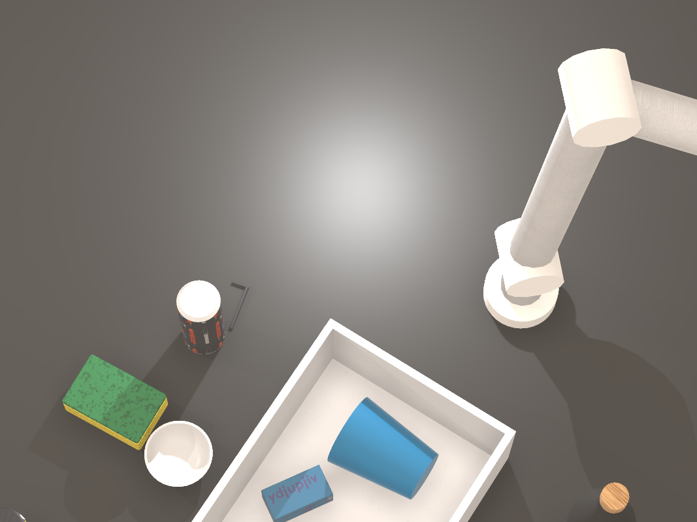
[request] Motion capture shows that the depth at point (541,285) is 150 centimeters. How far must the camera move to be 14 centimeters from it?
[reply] That would be 136 centimeters.
